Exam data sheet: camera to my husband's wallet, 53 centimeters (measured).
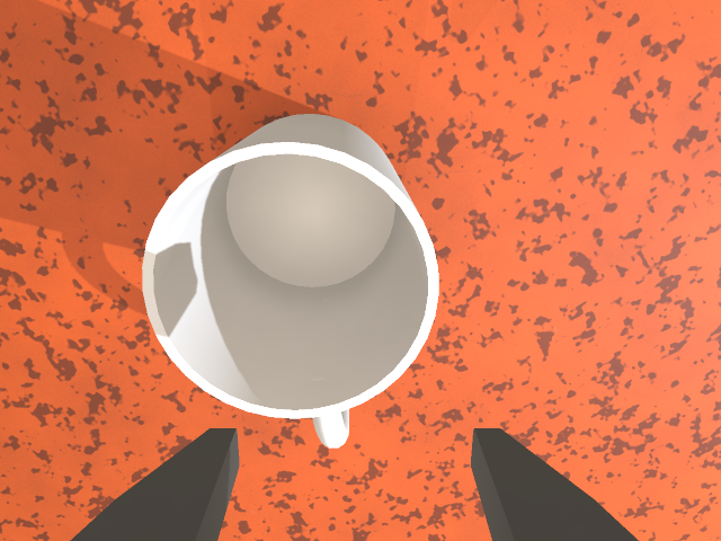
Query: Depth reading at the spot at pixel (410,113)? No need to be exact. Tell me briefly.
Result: Looks like 24 centimeters.
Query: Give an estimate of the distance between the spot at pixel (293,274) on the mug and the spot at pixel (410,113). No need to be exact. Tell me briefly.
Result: Around 9 centimeters.
